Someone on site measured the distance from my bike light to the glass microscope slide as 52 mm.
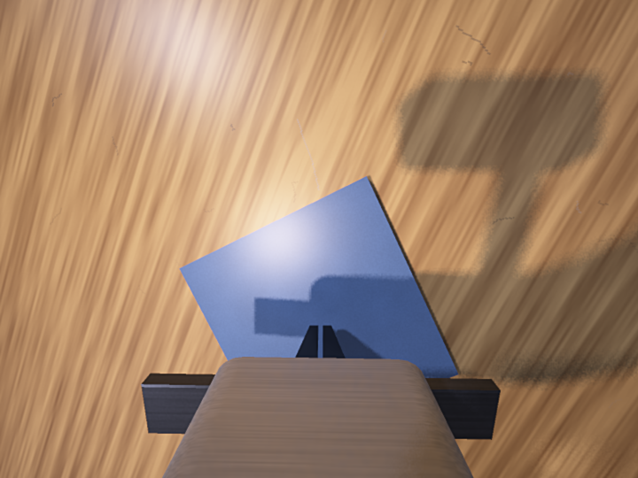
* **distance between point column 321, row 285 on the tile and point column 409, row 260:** 44 mm
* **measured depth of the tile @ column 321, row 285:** 144 mm
